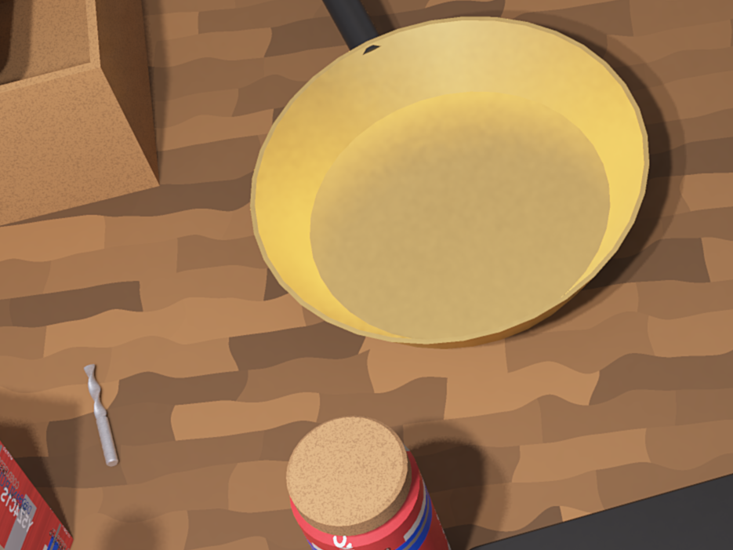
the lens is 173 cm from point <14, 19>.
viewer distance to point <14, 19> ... 173 cm
